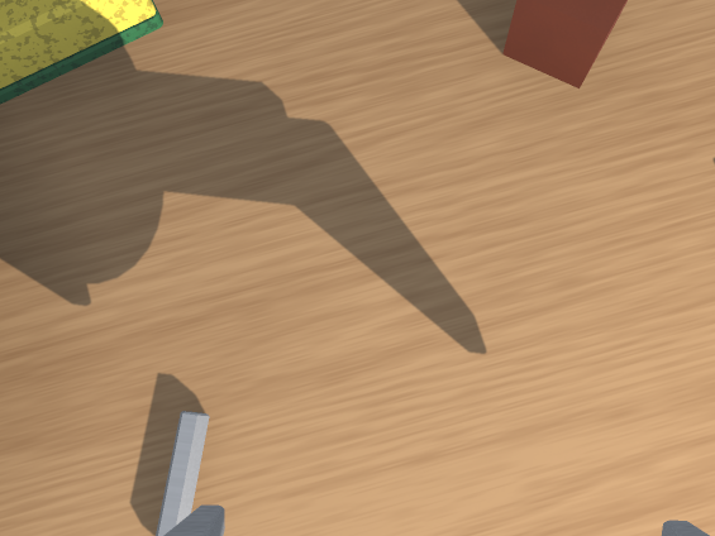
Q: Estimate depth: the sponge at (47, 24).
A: 20.6 centimeters
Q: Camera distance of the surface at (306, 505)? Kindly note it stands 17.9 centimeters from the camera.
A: 17.9 centimeters
